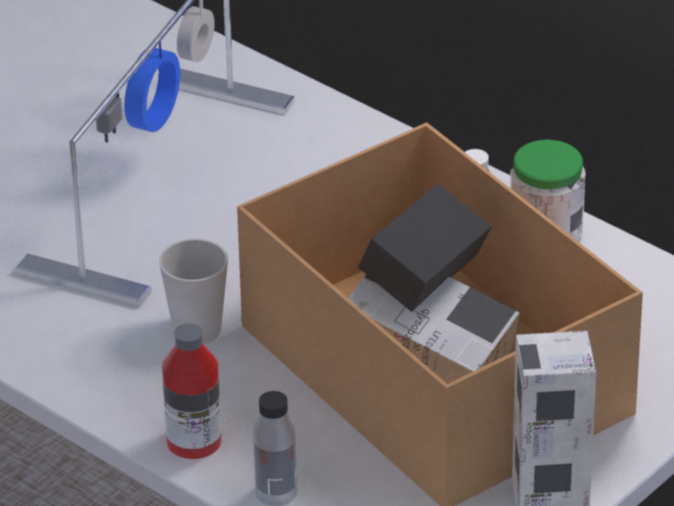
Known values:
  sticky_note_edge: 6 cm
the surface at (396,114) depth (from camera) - 437 cm.
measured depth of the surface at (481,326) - 353 cm.
